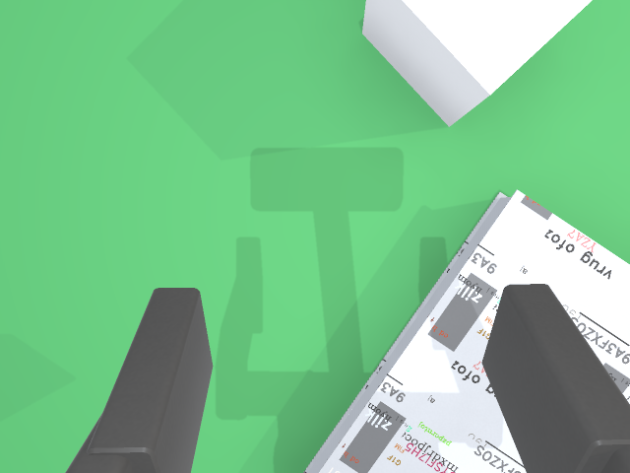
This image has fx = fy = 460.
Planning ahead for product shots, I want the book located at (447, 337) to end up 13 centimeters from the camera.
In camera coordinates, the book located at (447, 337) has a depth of 18.3 centimeters.
